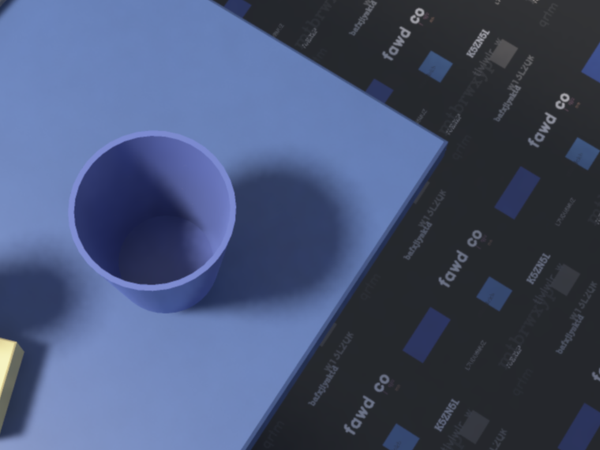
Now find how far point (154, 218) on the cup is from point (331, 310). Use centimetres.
11.7 centimetres
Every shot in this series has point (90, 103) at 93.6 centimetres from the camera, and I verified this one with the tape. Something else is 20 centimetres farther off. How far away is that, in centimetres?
113.6 centimetres
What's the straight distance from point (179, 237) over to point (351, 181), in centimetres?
10.8 centimetres
